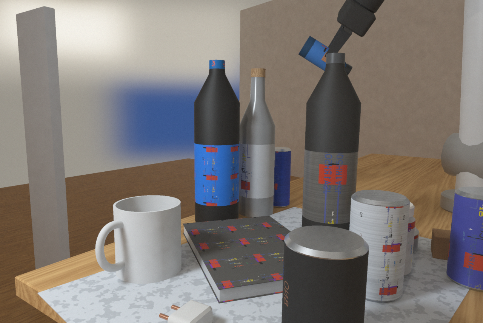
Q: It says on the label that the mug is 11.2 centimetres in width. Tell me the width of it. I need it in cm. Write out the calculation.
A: Physical size ≈ 11.2 cm (from the question)
So the width is 11.2 cm.
